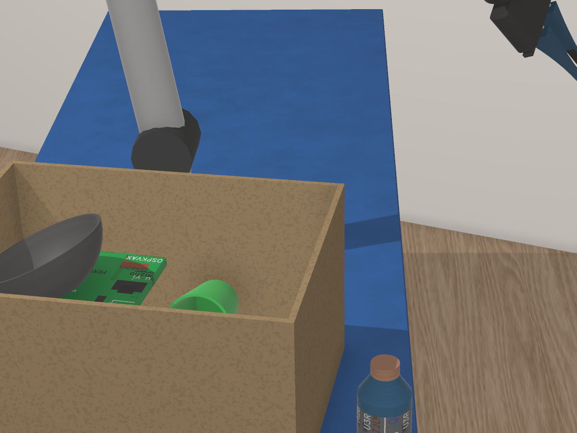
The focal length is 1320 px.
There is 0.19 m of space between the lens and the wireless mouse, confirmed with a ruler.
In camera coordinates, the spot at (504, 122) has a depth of 3.6 m.
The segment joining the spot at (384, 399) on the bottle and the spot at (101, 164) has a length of 0.9 m.
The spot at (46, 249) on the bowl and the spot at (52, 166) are 0.1 m apart.
